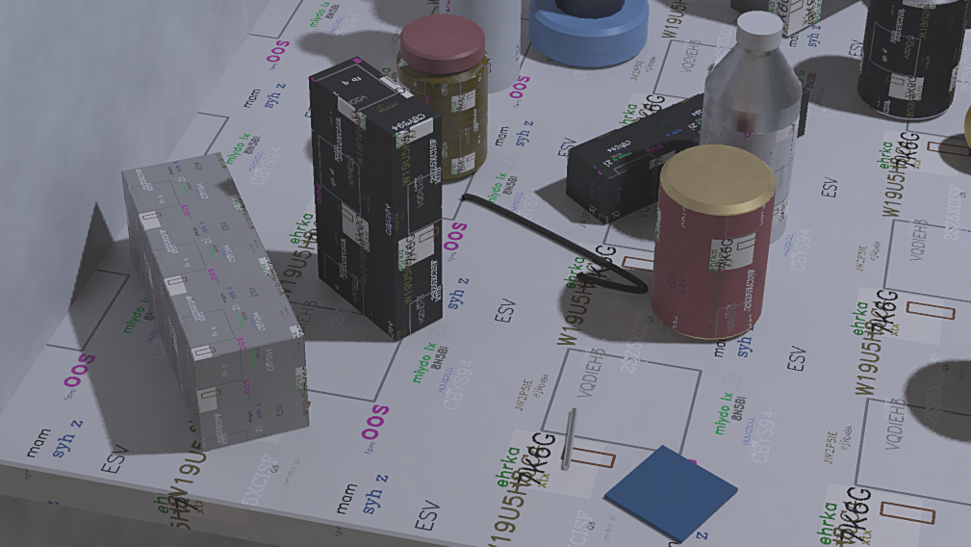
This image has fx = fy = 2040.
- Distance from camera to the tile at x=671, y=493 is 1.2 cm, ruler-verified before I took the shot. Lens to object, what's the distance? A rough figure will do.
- It looks closer to 1.2 metres, so I'd double-check that 1.2 cm.
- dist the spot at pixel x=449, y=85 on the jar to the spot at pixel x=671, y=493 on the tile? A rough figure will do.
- 0.4 metres
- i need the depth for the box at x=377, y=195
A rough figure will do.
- 1.3 metres
